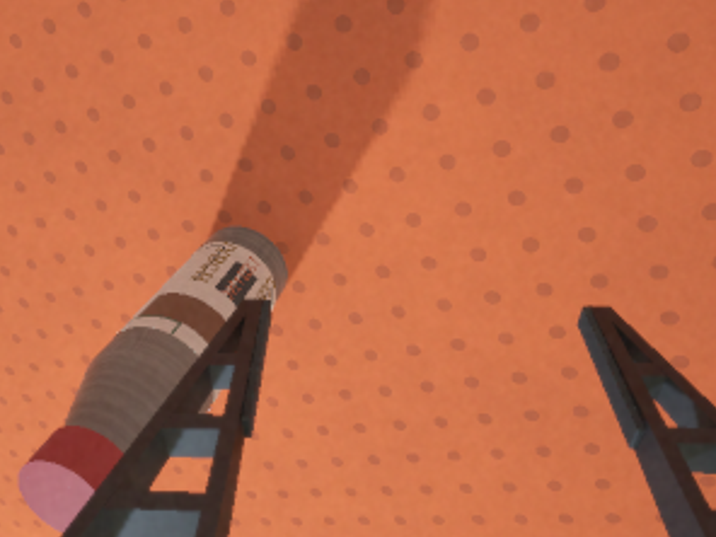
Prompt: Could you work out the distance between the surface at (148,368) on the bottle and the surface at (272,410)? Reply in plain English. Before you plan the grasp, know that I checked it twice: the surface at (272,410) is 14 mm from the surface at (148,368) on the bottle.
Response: I think there's been a mix-up: it looks like 14 centimeters, not 14 mm.

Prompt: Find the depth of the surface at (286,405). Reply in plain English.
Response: Maybe 32.4 centimeters.

